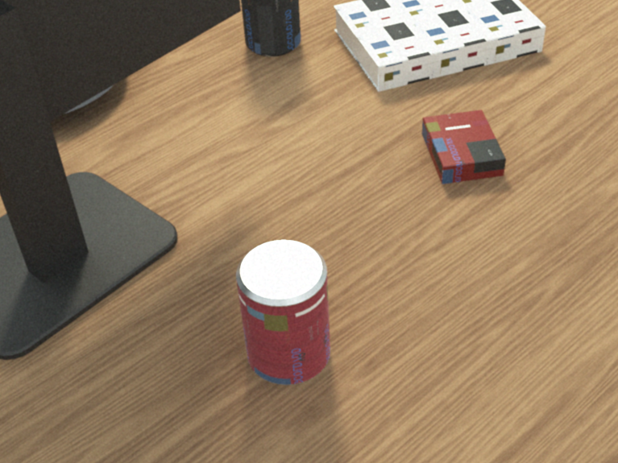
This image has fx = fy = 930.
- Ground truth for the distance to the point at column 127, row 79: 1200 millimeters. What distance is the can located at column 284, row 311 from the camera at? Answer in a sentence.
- The range from the camera to the can located at column 284, row 311 is 758 millimeters.
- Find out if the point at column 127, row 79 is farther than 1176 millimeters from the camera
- Yes.
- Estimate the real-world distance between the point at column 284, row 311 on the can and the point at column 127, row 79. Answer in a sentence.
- The direct distance between the point at column 284, row 311 on the can and the point at column 127, row 79 works out to 556 millimeters.
